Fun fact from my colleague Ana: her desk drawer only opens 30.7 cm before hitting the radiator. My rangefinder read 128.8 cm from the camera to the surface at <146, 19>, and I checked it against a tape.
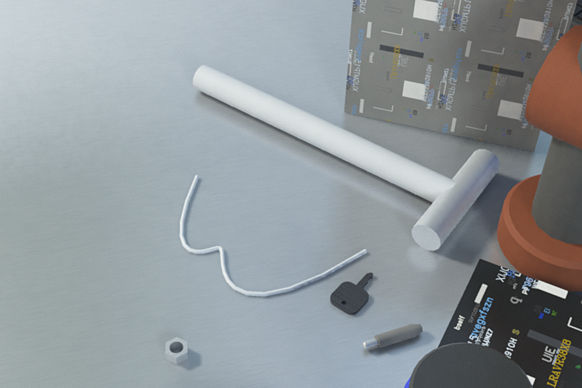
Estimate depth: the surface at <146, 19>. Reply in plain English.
The answer is 128.8 cm.

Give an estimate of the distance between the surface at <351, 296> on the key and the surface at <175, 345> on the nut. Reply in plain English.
It comes to 18.5 cm.

